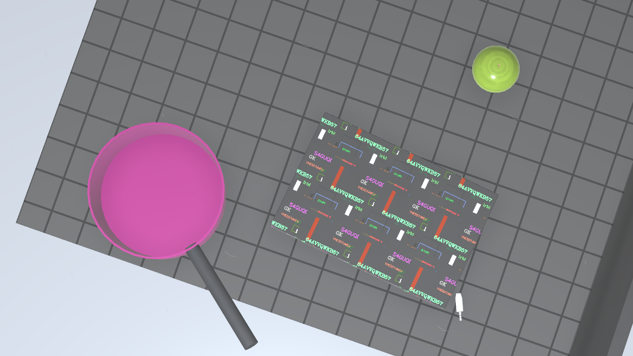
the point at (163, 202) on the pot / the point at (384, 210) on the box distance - 0.34 m
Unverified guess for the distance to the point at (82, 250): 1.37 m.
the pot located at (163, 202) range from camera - 2.49 m
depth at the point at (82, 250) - 3.31 m
